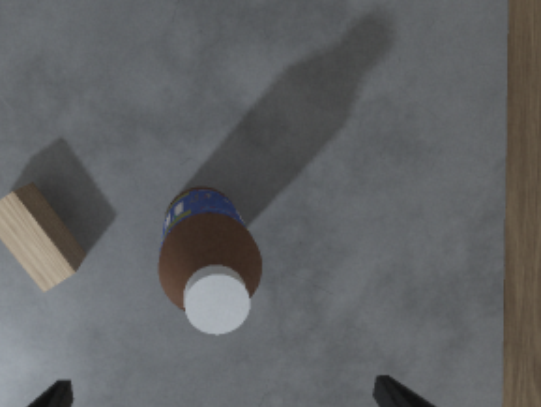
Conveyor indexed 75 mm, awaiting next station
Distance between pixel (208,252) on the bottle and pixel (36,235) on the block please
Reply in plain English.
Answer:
Close to 147 mm.
